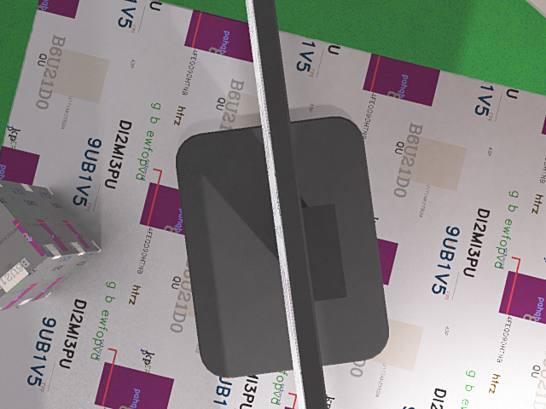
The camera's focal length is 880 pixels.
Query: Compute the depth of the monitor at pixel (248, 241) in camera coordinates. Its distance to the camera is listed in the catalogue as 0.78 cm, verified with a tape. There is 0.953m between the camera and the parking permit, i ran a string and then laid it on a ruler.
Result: Roughly 0.78m. The 0.78 cm figure must have the wrong number or unit.
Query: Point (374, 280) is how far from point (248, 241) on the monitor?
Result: 0.117m
